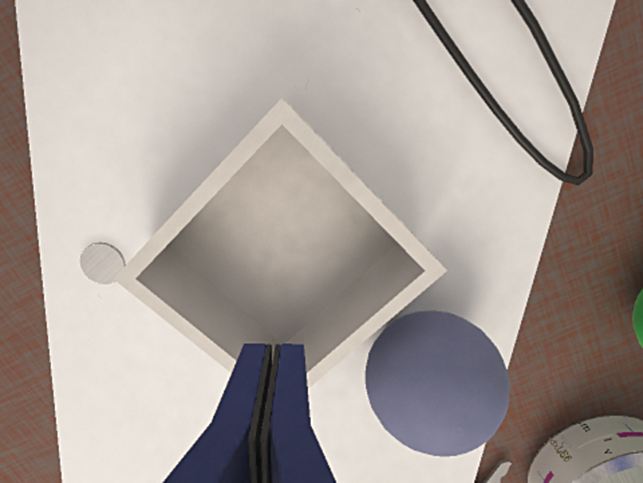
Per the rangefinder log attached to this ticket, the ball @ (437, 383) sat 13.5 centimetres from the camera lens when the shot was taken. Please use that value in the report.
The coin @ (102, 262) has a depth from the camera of 16.3 centimetres.
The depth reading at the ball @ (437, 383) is 13.5 centimetres.
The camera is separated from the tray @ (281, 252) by 16.5 centimetres.
